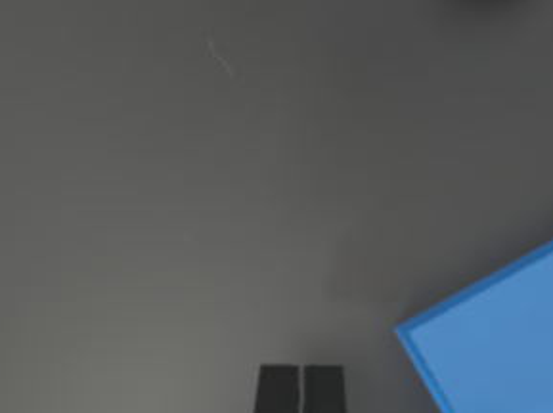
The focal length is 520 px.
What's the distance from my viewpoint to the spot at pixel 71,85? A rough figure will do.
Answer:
around 0.2m
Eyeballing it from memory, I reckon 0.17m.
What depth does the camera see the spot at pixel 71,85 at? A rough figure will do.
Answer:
around 0.2m
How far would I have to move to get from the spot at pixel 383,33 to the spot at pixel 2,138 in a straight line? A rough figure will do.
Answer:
around 0.15m
